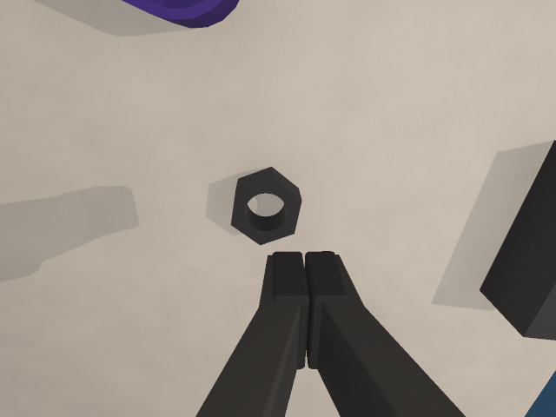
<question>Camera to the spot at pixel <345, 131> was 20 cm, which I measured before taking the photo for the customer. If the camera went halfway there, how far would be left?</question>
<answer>10 cm.</answer>
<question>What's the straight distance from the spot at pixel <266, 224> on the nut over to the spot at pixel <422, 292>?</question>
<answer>13.7 cm.</answer>
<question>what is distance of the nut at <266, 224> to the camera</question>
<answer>21.1 cm.</answer>
